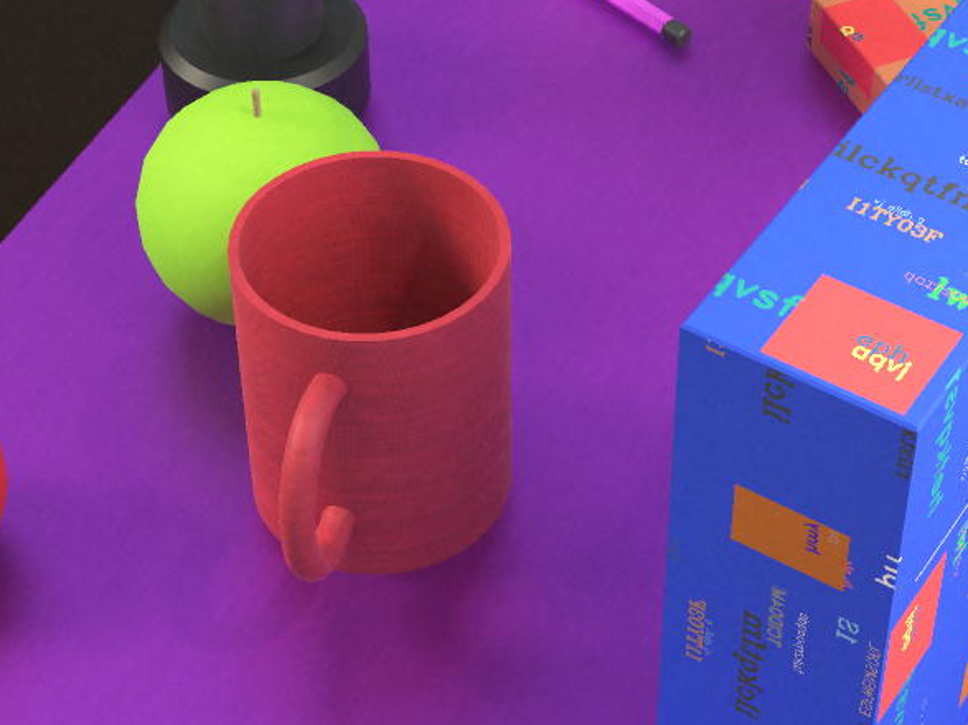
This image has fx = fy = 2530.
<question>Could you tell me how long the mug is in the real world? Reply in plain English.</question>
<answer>Approximately 127 millimetres.</answer>
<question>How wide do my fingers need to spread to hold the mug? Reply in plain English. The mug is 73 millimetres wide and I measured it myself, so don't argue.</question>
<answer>73 millimetres</answer>
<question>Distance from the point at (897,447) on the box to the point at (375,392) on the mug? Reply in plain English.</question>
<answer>Straight line: 202 millimetres.</answer>
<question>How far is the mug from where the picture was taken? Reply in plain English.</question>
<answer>That's 673 millimetres.</answer>
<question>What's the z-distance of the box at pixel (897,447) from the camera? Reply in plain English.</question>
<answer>It's 516 millimetres away.</answer>
